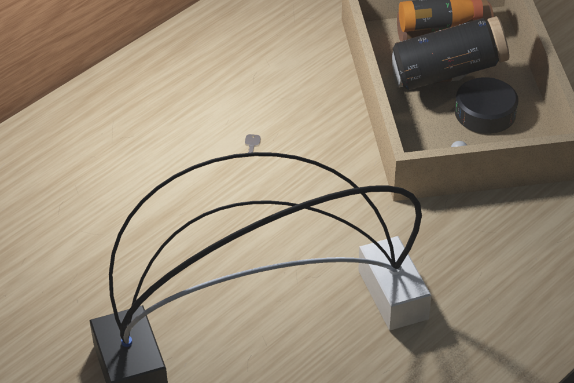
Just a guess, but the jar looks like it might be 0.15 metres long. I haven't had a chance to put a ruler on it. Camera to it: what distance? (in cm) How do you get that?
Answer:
Actual span ≈ 14.9 cm
Endpoints: (397, 67), (505, 37)
Apparent span = √((505 - 397)² + (67 - 37)²) = 112 px
Focal length ≈ 1390 px
Depth = focal length × actual span / apparent span = 1390 × 14.9 / 112 = 184.9 cm
